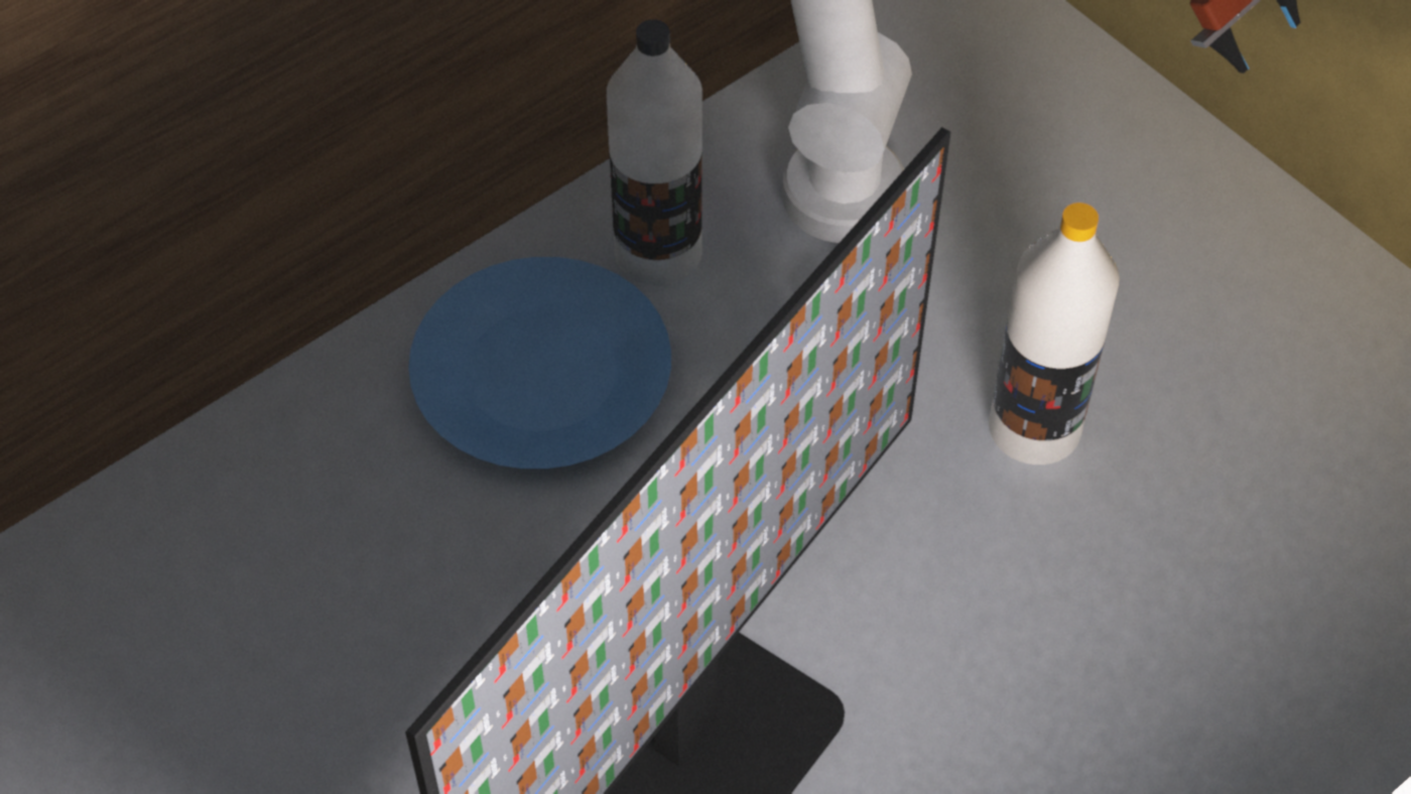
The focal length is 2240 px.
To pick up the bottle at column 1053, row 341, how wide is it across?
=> about 0.09 m
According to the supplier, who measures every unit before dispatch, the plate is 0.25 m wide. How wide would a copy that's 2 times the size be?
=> 0.5 m
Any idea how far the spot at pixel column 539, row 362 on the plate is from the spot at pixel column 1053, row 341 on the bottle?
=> about 0.51 m
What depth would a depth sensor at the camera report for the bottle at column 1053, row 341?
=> about 1.94 m
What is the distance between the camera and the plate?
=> about 2.16 m
